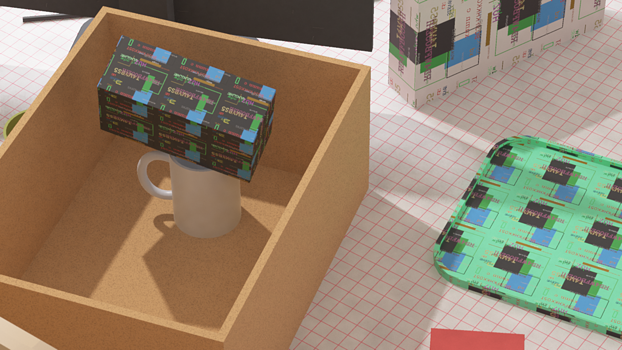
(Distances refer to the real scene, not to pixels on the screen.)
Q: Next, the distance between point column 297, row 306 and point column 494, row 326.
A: About 0.2 m, straight-line.
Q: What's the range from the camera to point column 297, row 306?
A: I'd say 1.78 m.
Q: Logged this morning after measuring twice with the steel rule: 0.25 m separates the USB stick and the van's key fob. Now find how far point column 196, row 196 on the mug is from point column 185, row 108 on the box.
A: I get 0.13 m.
